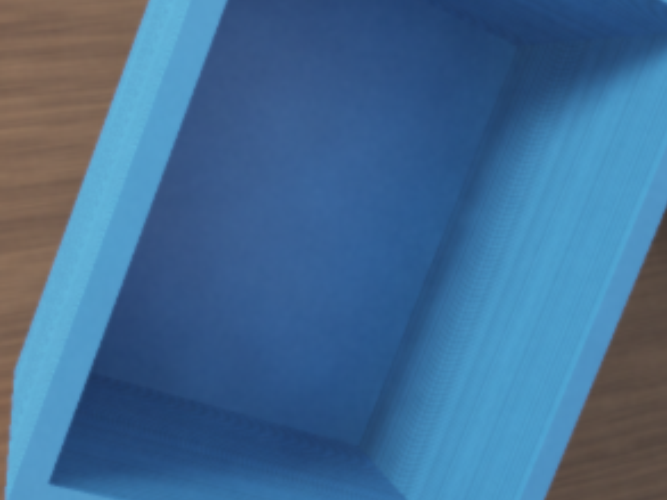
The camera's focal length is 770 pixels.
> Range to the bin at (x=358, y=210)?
Approx. 0.269 m.
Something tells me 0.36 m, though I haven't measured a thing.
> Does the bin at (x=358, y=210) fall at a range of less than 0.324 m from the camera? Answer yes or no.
Yes.
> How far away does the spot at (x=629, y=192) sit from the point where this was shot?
Approx. 0.212 m.
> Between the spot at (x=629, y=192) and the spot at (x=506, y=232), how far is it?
Approx. 0.046 m.
